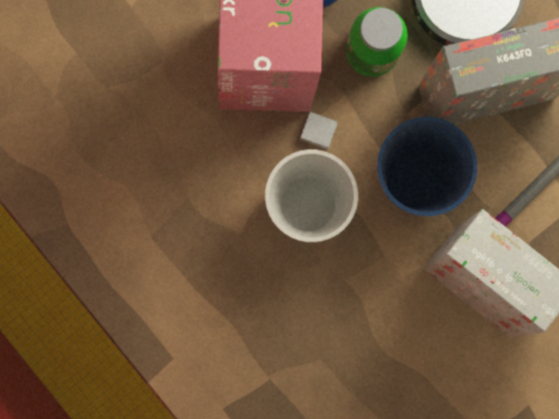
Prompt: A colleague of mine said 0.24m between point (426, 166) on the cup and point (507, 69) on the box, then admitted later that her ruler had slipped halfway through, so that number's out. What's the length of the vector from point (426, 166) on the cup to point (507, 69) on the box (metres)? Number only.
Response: 0.2

